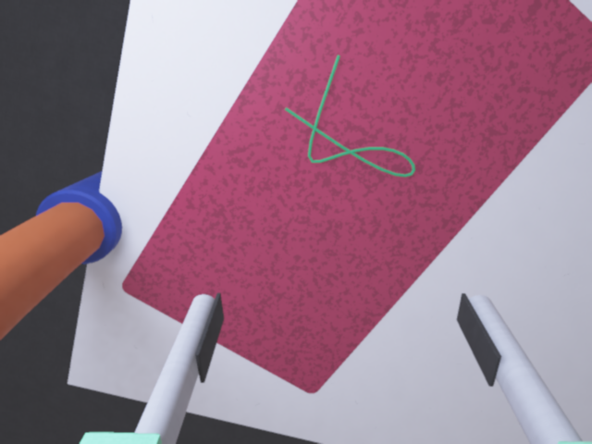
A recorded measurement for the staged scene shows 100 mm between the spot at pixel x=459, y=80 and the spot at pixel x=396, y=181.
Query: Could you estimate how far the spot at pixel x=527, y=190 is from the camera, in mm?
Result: 369 mm
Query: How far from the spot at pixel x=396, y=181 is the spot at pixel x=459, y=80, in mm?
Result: 100 mm
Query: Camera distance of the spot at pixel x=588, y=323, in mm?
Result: 419 mm
